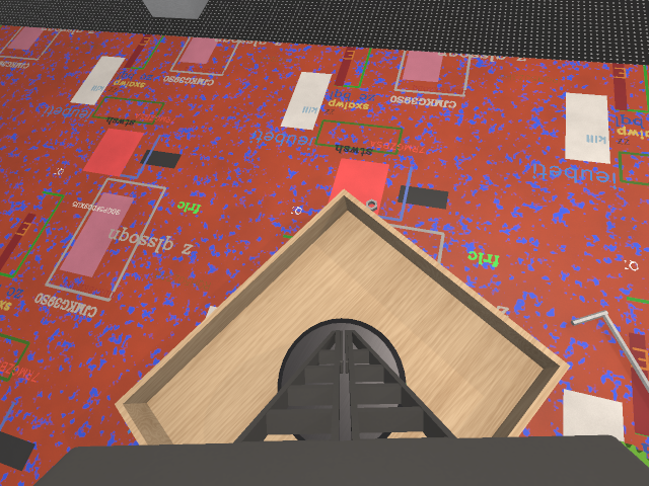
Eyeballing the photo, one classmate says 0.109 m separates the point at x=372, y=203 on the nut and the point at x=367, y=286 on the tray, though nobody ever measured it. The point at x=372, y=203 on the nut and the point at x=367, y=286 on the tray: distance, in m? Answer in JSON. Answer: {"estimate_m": 0.078}
